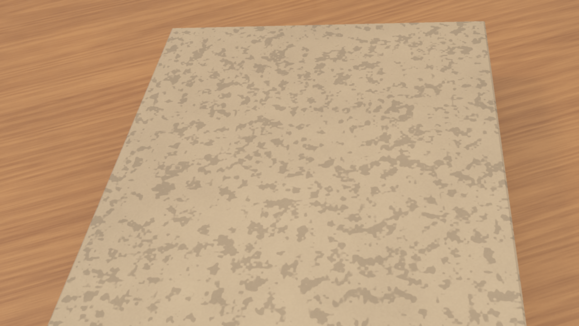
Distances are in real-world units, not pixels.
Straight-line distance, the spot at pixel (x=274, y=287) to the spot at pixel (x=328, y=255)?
approx 0.02 m

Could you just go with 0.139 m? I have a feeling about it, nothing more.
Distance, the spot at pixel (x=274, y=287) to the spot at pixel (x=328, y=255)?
approx 0.02 m

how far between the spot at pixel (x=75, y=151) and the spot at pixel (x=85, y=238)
It comes to 0.091 m.

